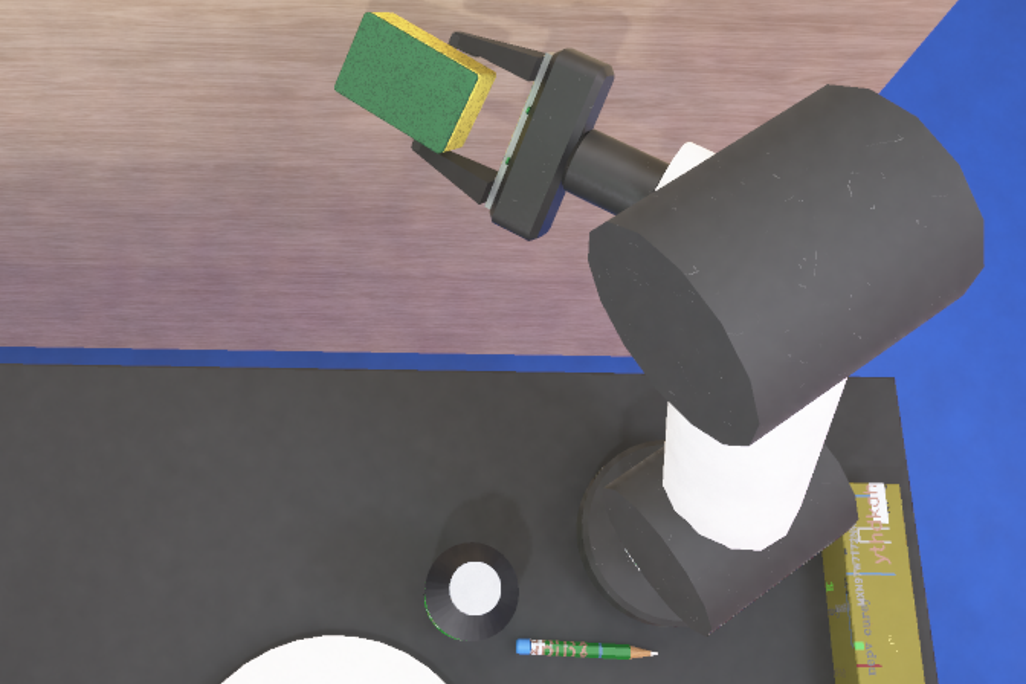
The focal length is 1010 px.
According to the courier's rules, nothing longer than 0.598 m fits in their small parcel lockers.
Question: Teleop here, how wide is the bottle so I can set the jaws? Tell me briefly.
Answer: Approximately 0.057 m.

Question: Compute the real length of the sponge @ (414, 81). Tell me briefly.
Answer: Around 0.092 m long.

